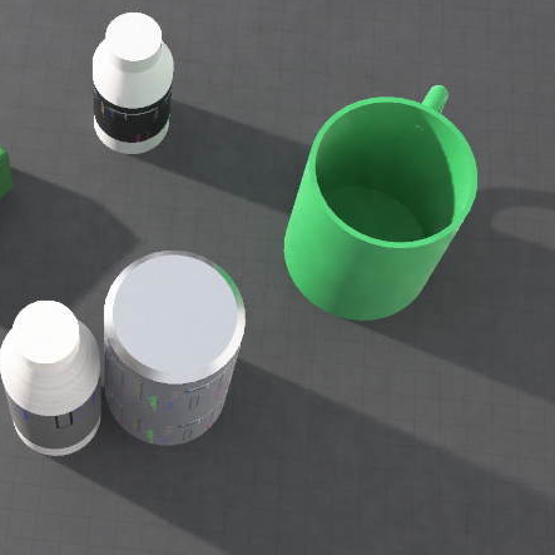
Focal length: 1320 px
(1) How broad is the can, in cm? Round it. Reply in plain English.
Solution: 6 centimetres wide.
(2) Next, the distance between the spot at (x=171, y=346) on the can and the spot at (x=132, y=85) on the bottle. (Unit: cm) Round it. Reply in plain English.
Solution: I get 17 centimetres.
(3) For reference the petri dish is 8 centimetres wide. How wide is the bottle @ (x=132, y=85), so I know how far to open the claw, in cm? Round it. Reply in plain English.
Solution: roughly 4 centimetres
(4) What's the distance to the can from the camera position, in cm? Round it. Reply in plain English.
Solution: About 60 centimetres.
